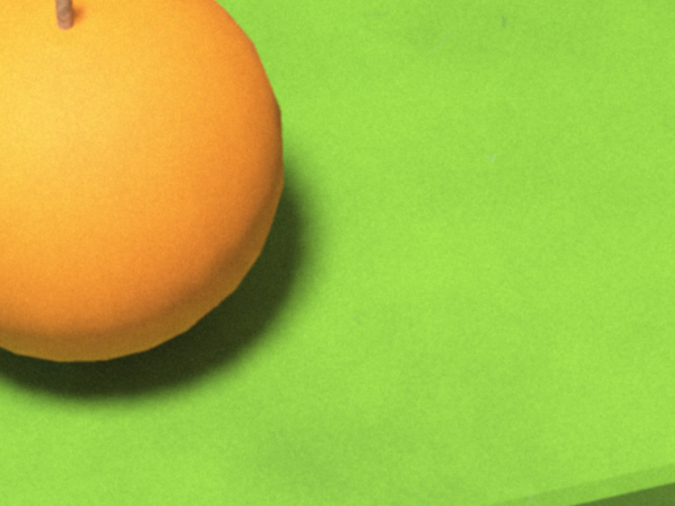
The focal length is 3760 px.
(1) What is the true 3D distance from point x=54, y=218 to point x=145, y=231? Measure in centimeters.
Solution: 1.3 centimeters
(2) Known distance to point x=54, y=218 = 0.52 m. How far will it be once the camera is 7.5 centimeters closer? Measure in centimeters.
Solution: 44.5 centimeters
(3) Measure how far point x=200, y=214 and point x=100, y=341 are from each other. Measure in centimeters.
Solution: 2.5 centimeters
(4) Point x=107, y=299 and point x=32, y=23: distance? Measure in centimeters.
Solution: 4 centimeters
